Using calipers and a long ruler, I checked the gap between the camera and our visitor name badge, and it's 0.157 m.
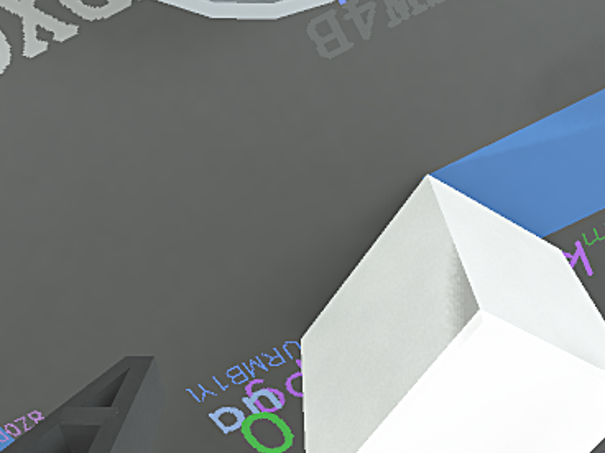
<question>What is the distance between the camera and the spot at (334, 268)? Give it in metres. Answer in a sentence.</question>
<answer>The distance from the camera to the spot at (334, 268) is 0.203 m.</answer>
